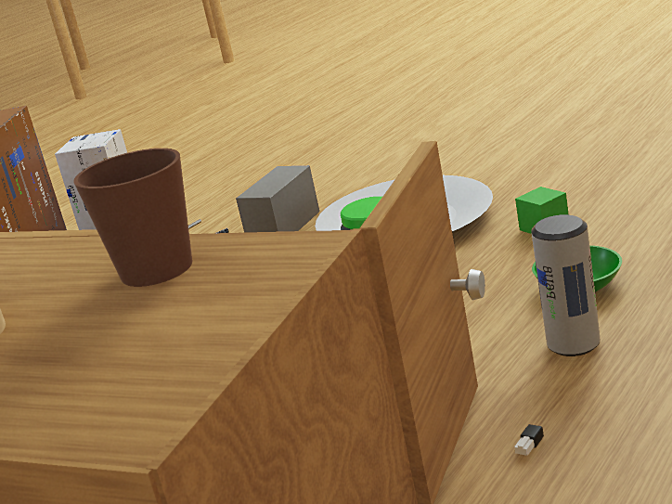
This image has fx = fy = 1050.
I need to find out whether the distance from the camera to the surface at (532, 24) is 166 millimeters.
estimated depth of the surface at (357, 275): 764 millimeters
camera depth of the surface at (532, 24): 2365 millimeters
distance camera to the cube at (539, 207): 1298 millimeters
